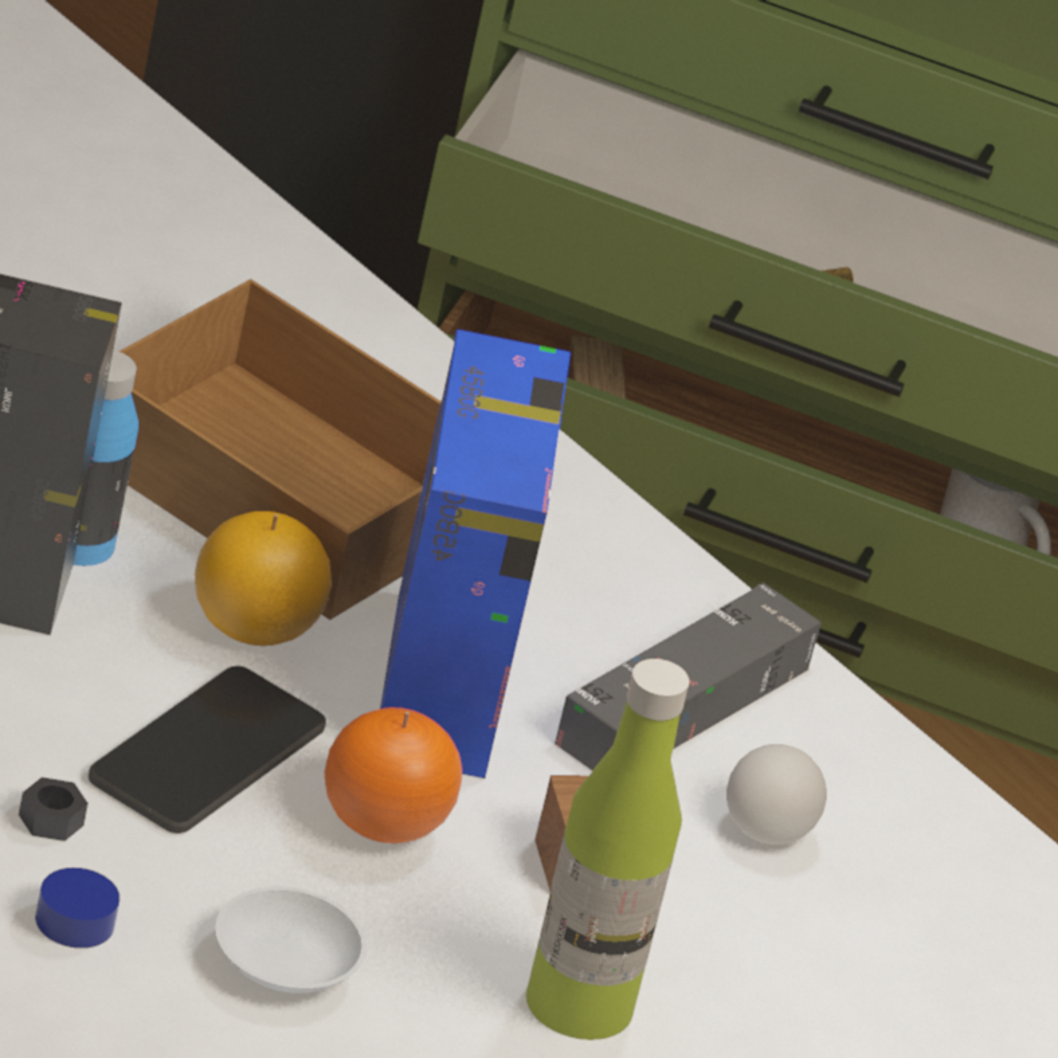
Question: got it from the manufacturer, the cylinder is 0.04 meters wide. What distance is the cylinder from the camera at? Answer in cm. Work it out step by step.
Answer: Real span = 4.0 cm, as given
Edge pixels: (38, 899), (115, 915)
Span in pixels = sqrt((115 - 38)**2 + (915 - 899)**2) = 79 px
Focal length ~ 7600 px
Depth = focal length * real span / span in pixels = 7600 * 4.0 / 79 = 384.8 cm
